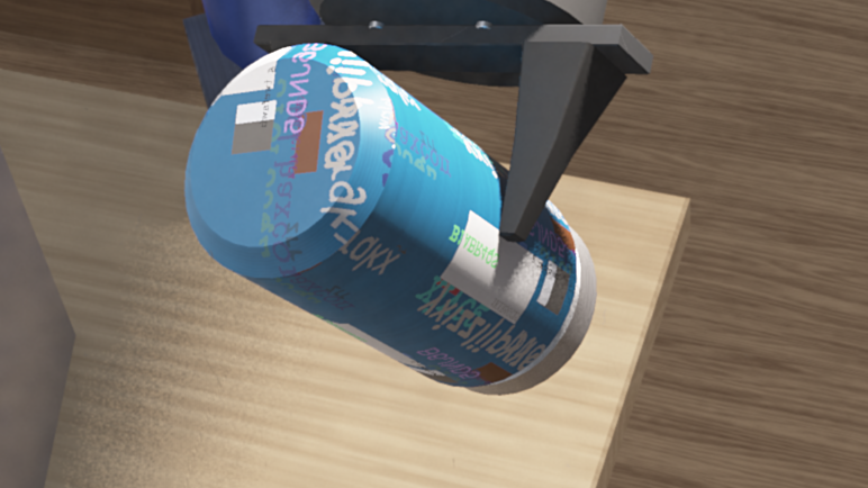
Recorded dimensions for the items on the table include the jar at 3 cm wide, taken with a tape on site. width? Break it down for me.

Physical span = 3.0 cm (from the question)
Answer: 3.0 cm
